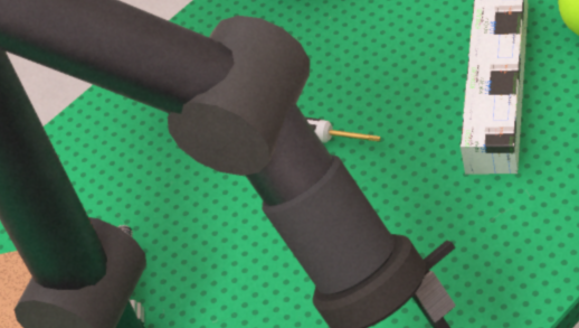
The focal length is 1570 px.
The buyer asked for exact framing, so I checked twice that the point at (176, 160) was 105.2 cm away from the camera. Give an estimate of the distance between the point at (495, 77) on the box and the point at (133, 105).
25.6 cm
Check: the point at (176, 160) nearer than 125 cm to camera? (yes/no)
Yes
